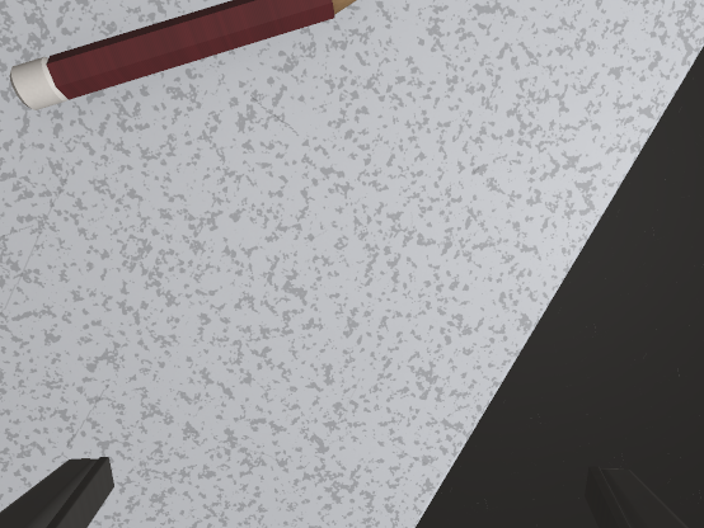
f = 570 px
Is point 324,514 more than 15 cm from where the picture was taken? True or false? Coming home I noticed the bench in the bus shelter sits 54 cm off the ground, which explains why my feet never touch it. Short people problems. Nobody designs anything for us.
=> True
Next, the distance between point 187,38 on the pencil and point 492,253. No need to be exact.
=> 10 cm
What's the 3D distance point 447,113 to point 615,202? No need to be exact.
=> 110 cm
